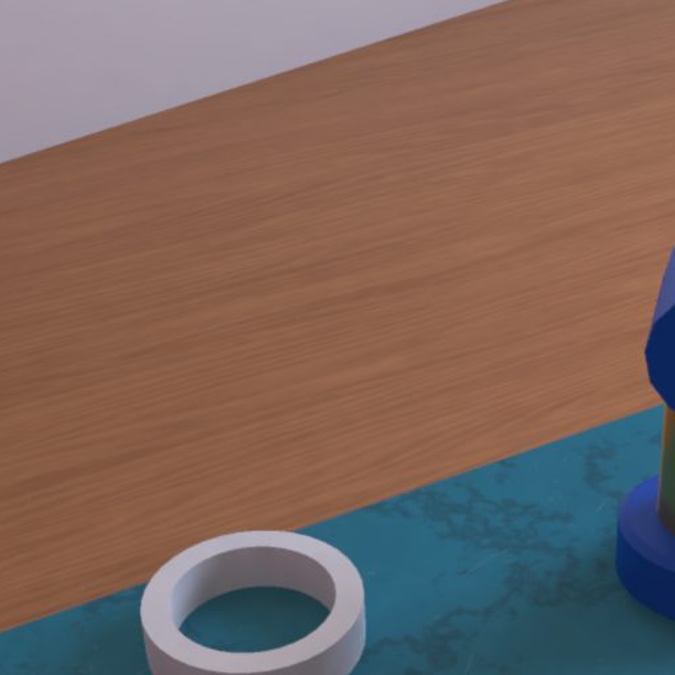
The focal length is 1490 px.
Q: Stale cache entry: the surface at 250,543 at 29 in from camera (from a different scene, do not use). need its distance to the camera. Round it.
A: Close to 28 in.
